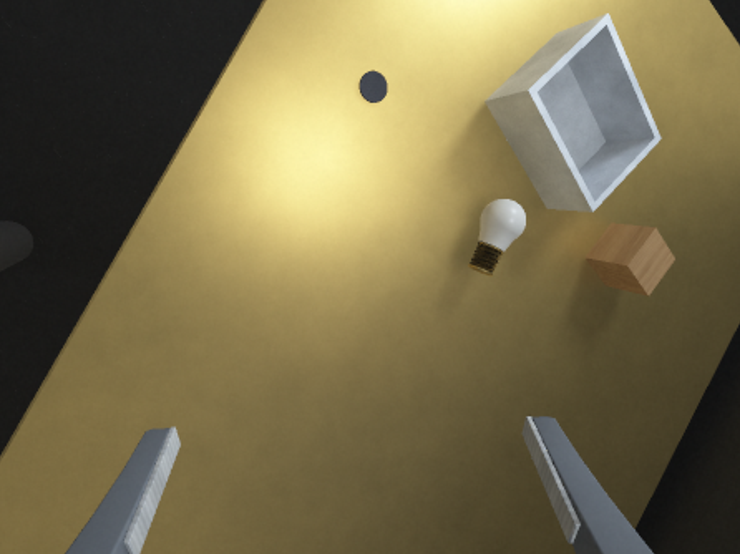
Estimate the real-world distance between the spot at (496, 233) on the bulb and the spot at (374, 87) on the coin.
6.8 inches

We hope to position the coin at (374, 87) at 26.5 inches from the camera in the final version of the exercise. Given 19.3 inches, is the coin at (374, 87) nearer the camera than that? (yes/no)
yes

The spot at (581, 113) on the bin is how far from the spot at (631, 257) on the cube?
6.3 inches

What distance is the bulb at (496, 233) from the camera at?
16.5 inches

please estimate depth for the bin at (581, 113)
18.5 inches

